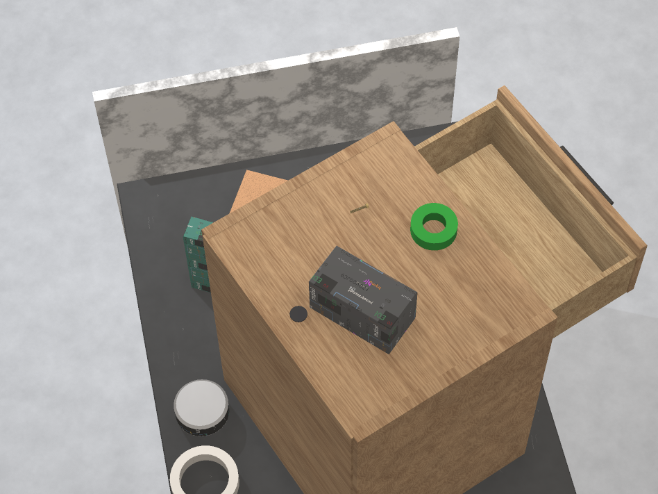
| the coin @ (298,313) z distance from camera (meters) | 2.12 |
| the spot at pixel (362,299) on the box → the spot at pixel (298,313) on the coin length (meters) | 0.11 |
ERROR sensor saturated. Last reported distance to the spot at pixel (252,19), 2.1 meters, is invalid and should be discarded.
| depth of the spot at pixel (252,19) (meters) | 3.84 |
